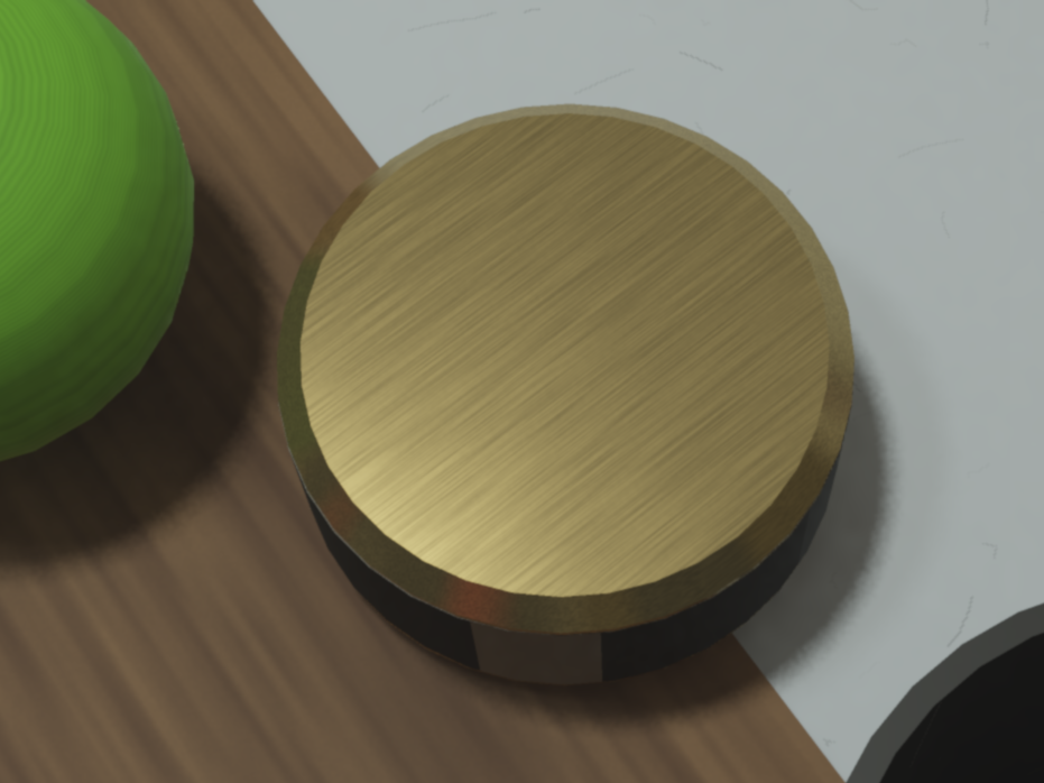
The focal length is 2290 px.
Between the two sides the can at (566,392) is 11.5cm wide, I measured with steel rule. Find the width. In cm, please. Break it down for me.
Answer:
Actual size ≈ 11.5 cm (as stated)
So the width is 11.5 cm.
